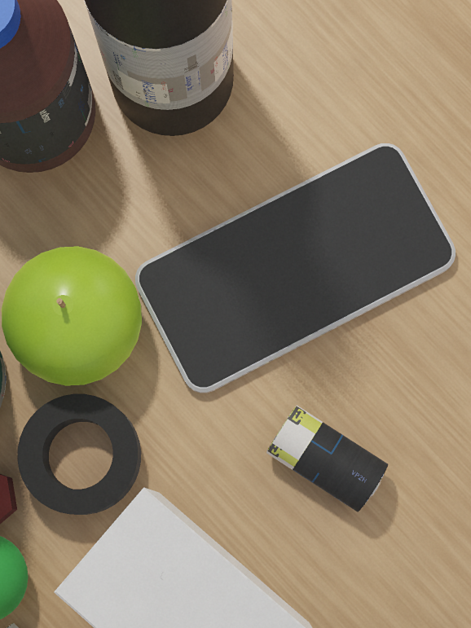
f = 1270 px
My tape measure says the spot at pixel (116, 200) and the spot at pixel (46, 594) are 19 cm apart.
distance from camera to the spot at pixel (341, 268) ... 60.5 cm.
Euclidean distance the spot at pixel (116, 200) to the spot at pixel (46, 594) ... 19 cm.
